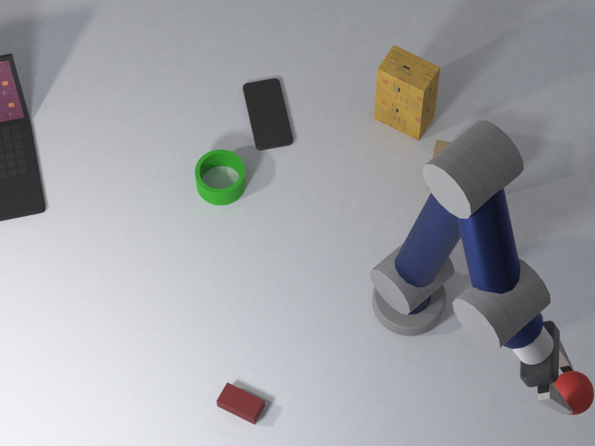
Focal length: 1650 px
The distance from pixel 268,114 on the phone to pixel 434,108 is 32 cm.
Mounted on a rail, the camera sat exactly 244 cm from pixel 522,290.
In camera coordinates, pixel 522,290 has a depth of 244 cm.
